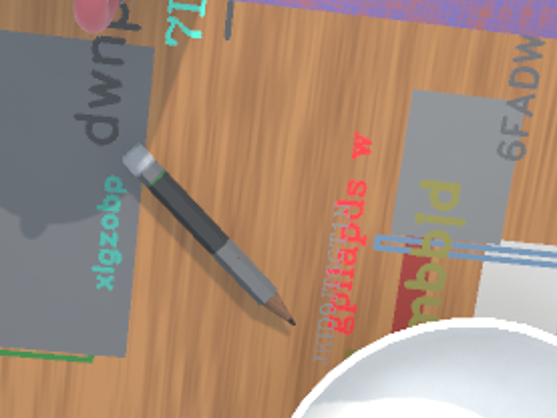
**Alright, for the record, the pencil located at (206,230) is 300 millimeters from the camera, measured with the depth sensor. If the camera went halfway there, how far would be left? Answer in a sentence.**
It works out to 150 millimeters.

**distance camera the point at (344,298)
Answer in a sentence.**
Relative to the camera, the point at (344,298) sits at a depth of 321 millimeters.

